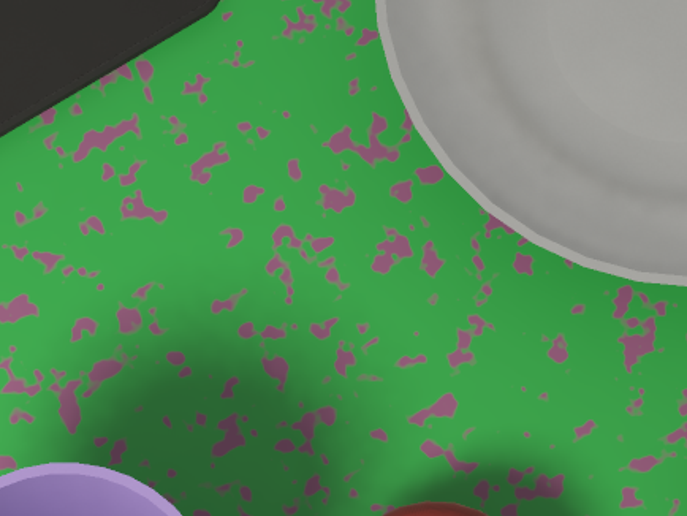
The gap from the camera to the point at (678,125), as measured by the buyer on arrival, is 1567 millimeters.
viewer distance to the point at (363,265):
1557 millimeters.
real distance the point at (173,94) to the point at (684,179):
204 millimeters.
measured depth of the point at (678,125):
1567 millimeters.
